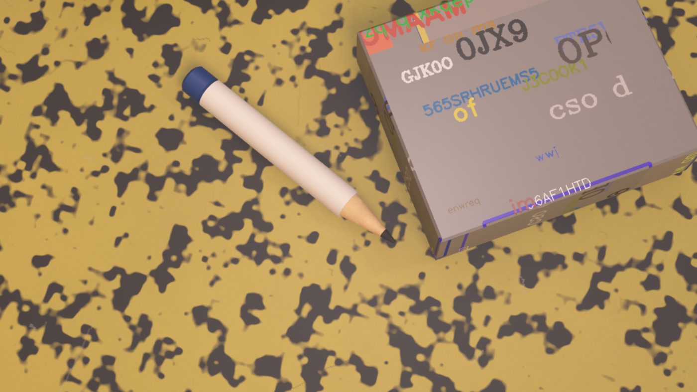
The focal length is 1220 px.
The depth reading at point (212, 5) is 42 centimeters.
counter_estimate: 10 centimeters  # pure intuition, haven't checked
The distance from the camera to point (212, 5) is 42 centimeters.
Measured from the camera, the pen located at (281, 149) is 39 centimeters away.
